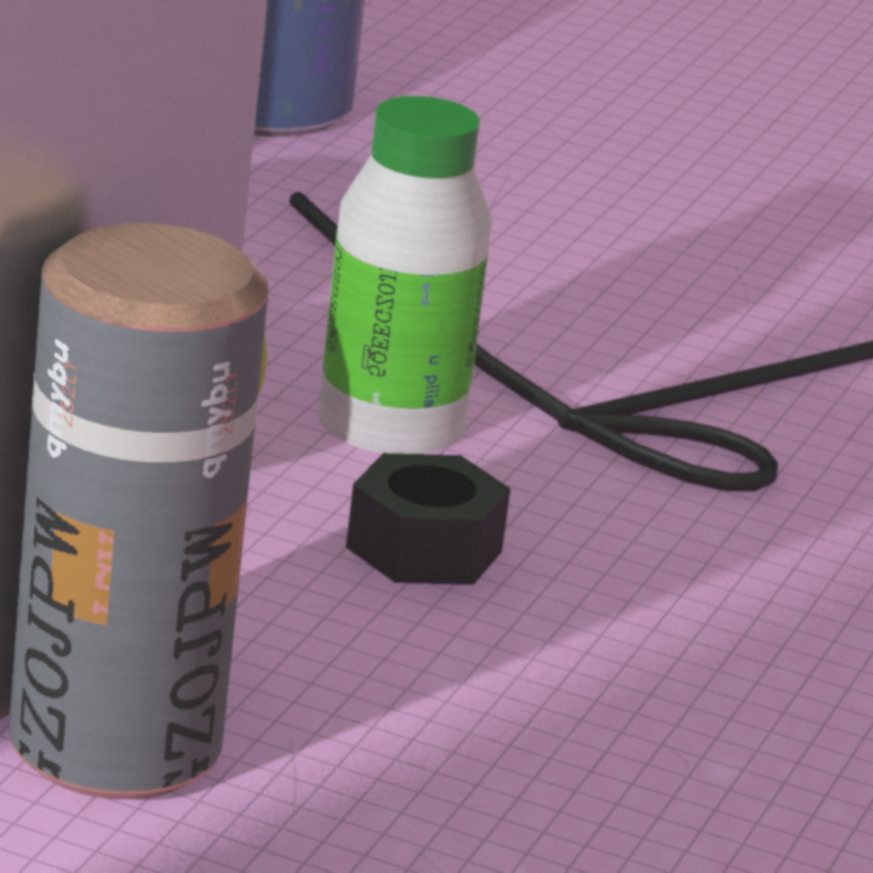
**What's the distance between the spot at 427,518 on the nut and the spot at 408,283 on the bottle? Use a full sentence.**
The vector from the spot at 427,518 on the nut to the spot at 408,283 on the bottle has a length of 0.084 m.

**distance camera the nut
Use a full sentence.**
The camera sees the nut at a depth of 1.046 m.

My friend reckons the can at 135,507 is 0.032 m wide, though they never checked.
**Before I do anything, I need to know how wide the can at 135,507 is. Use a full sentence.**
In reality, the can at 135,507 is 0.052 m wide.

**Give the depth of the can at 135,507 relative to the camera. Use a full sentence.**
The can at 135,507 is at a depth of 0.9 m.

